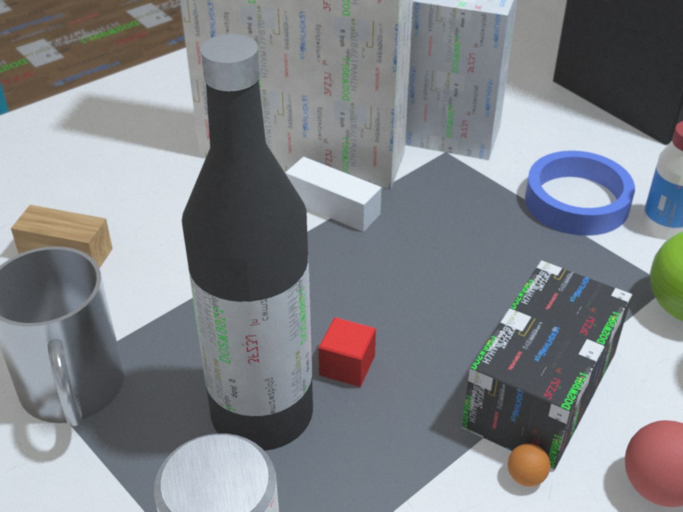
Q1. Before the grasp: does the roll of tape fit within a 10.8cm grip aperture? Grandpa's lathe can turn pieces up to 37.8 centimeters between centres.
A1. Yes.

